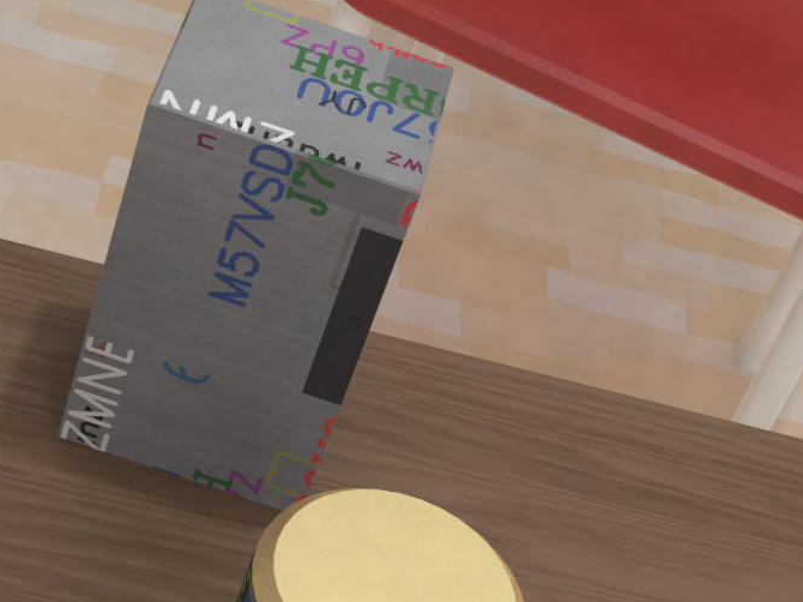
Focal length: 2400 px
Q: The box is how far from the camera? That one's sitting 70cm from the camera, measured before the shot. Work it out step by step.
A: Distance from the camera ≈ 70.0 cm (from the question)
No estimate is needed, so the answer is 70.0 cm.
